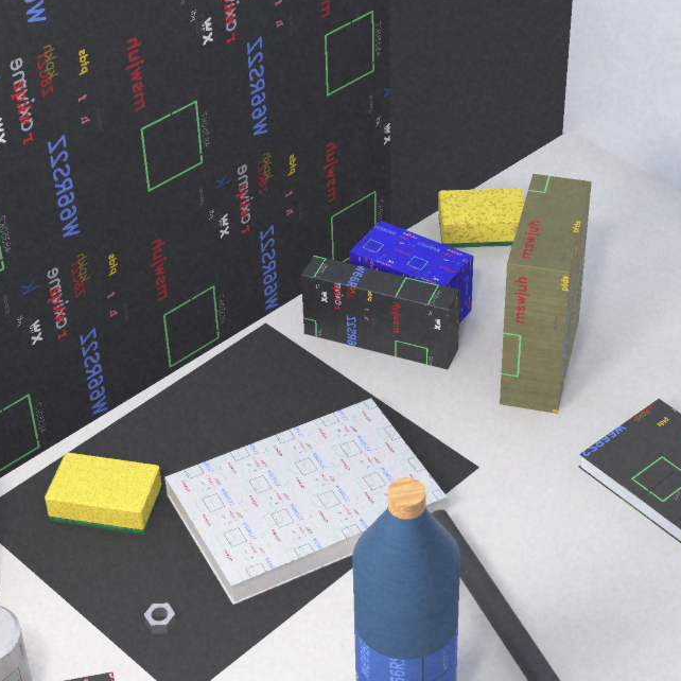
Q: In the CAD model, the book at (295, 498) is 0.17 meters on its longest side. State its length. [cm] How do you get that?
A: Real span = 17.0 cm (your figure)
Answer: 17.0 cm
